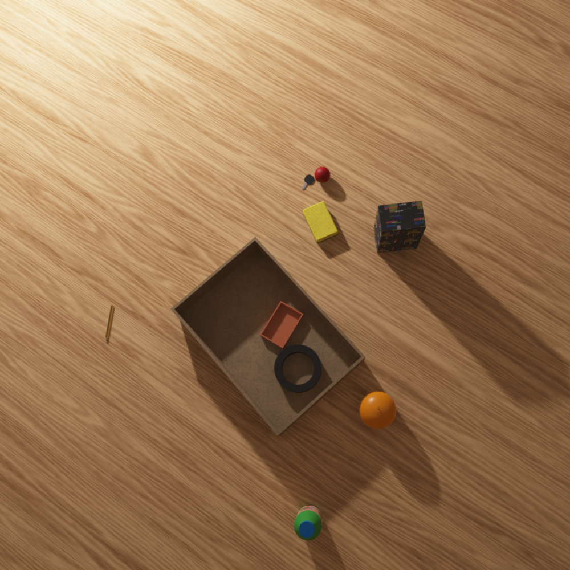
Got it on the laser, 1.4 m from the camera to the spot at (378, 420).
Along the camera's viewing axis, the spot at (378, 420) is 1.4 m out.
